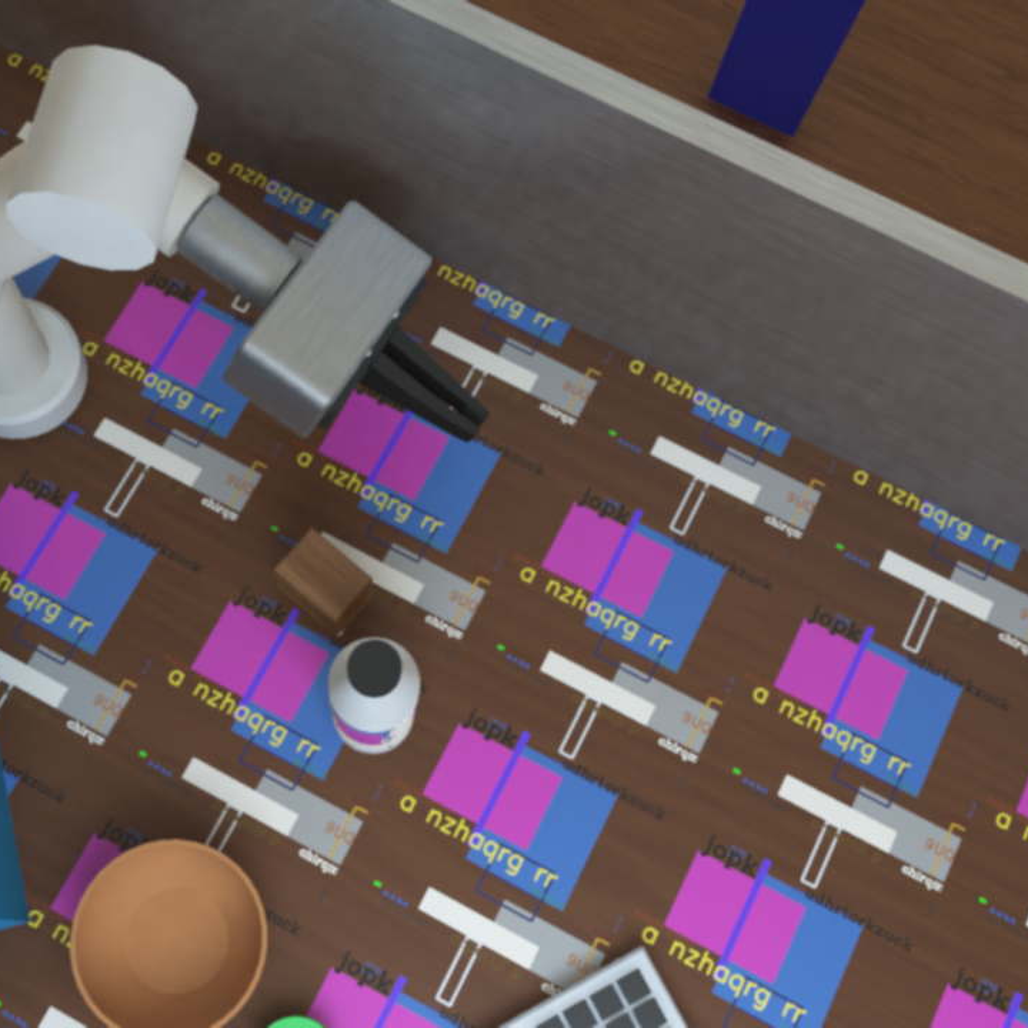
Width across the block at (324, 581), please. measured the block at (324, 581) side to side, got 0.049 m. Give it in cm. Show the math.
Physical size = 4.9 cm (as stated)
No estimate is needed, so the answer is 4.9 cm.
